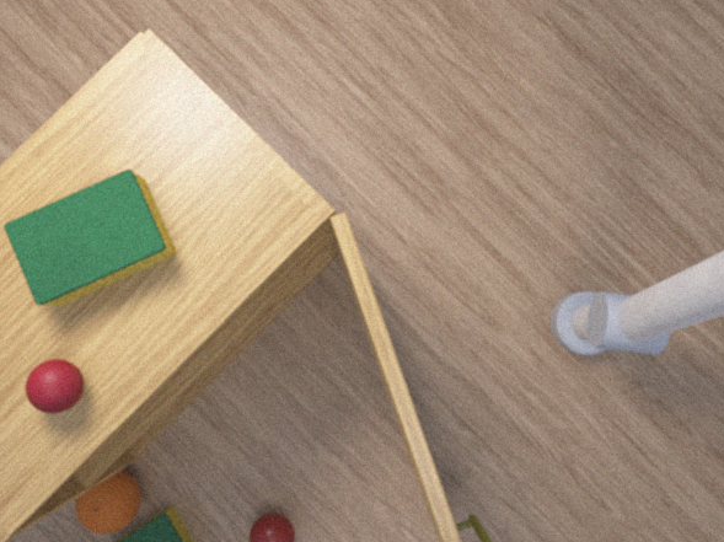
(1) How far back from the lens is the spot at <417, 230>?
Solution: 34.8 inches
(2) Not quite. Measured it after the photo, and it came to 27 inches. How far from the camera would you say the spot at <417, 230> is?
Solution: 27 inches
